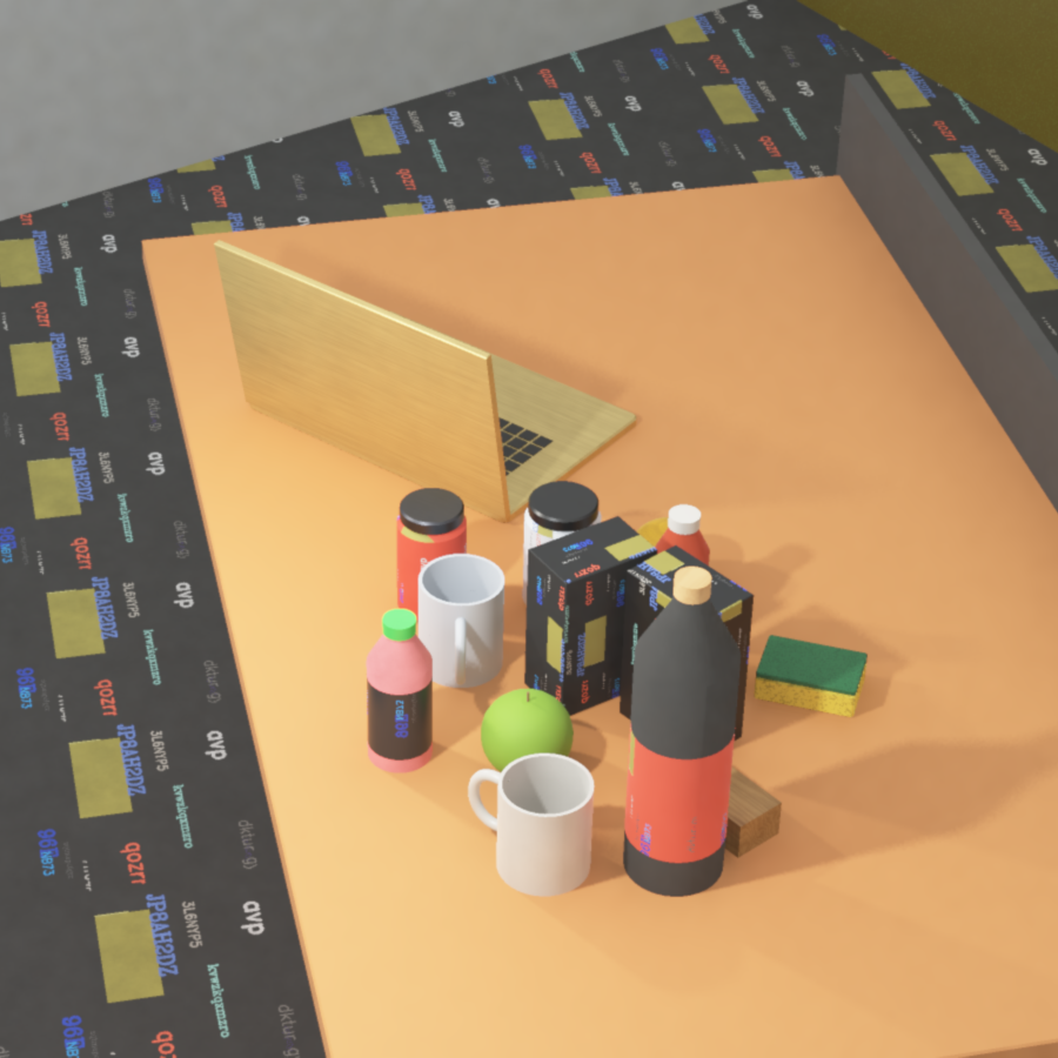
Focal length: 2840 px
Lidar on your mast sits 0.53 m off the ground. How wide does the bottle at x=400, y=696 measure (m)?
Close to 0.06 m.
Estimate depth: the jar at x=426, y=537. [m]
2.69 m or so.
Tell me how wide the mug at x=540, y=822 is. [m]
Somewhere near 0.09 m.
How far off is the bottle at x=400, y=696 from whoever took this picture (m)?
Maybe 2.52 m.
